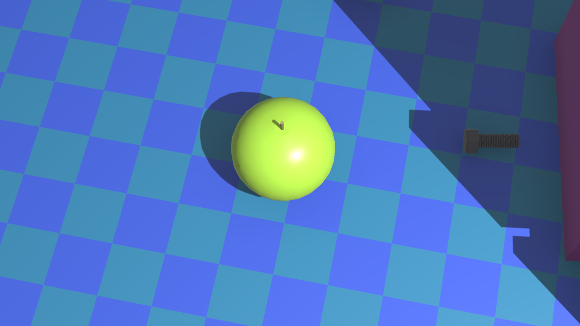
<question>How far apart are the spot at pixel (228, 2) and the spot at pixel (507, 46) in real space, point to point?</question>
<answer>around 24 cm</answer>
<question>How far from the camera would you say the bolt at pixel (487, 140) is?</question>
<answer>around 78 cm</answer>
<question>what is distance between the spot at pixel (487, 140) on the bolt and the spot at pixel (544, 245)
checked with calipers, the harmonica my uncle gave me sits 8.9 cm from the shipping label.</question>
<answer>around 9 cm</answer>
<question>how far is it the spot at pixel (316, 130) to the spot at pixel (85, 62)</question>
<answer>around 22 cm</answer>
